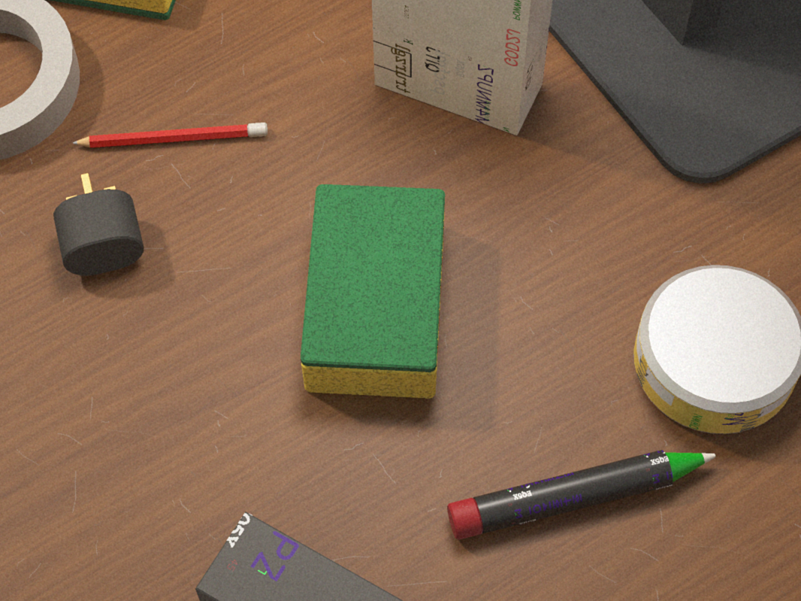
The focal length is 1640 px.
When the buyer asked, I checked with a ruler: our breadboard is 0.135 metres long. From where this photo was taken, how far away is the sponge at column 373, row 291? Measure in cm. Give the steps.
True size ≈ 11.3 cm
Edge pixels: (367, 394), (377, 187)
Apparent size = sqrt((377 - 367)^2 + (394 - 187)^2) = 207 px
Depth = focal length * true size / apparent size = 1640 * 11.3 / 207 = 89.5 cm
